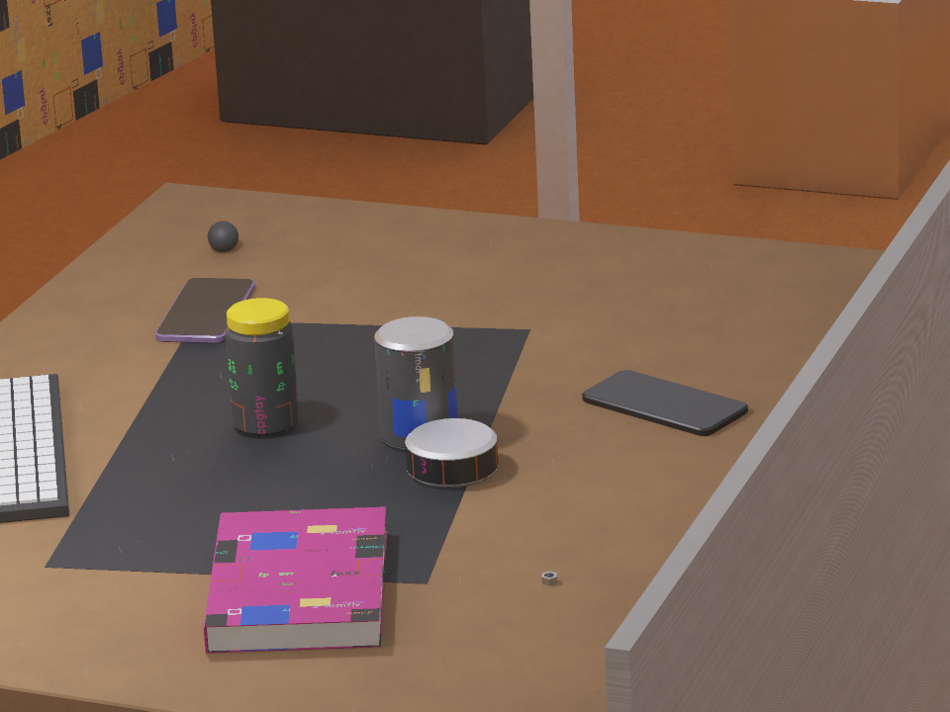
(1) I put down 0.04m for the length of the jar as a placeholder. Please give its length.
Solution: Roughly 0.13m at its longest.
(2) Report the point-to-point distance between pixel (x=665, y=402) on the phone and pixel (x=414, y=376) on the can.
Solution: It comes to 0.26m.
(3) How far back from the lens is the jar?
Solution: About 3.56m.
